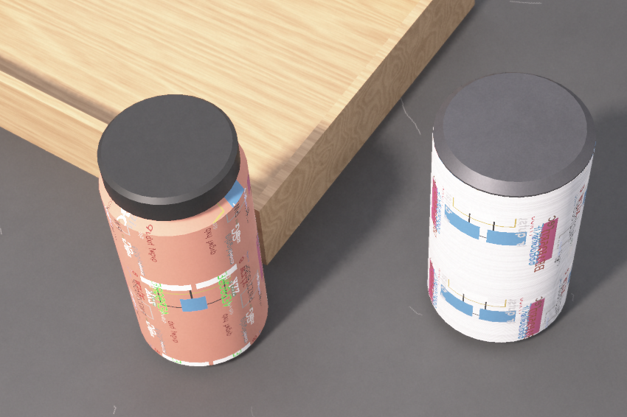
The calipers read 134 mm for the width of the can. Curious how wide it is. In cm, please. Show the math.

Actual size ~ 13.4 cm, as given
So the width is 13.4 cm.
